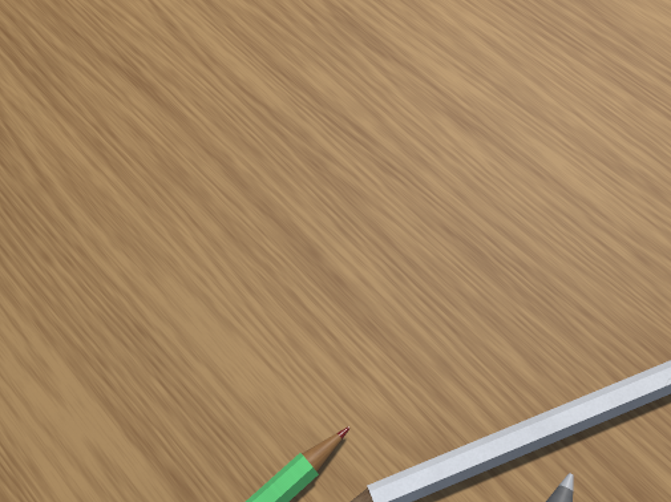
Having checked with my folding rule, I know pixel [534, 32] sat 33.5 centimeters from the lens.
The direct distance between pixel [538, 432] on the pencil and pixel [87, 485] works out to 16.4 centimeters.
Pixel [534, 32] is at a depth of 33.5 centimeters.
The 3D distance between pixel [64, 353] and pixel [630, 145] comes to 25 centimeters.
